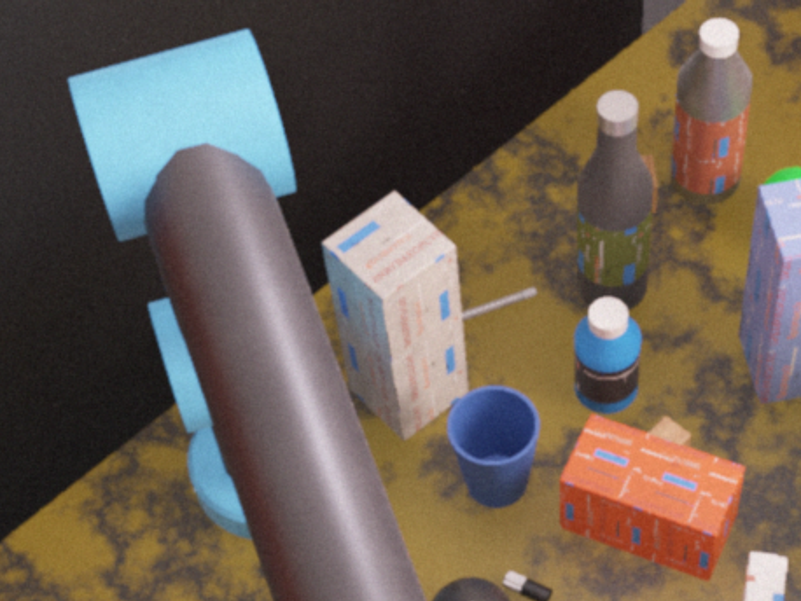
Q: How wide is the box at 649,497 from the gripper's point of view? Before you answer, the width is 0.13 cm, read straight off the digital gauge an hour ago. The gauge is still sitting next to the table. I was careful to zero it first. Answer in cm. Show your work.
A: 0.13 cm can't be right, so I'll go by the picture.
Depth ≈ 139.9 cm
Opposite edges: (567, 466), (729, 525)
Size in pixels = √((729 - 567)² + (525 - 466)²) = 172 px
Focal length ≈ 1870 px
Real size = depth × size in pixels / focal length = 139.9 × 172 / 1870 = 12.9 cm
